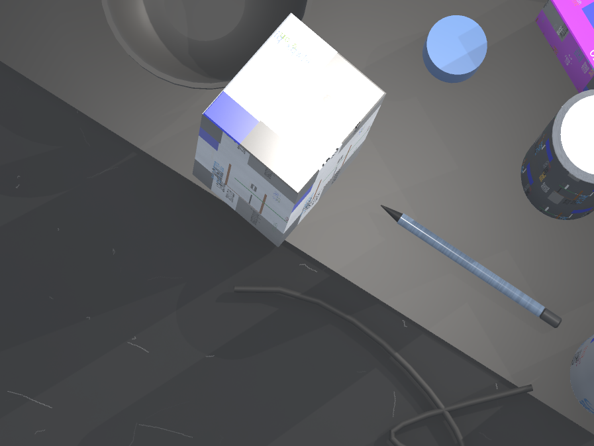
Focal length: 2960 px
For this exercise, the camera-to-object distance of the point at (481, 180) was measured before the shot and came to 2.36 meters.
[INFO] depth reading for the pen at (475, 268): 2.34 meters
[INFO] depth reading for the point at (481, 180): 2.36 meters
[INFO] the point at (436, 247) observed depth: 2.34 meters
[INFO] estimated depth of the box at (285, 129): 2.1 meters
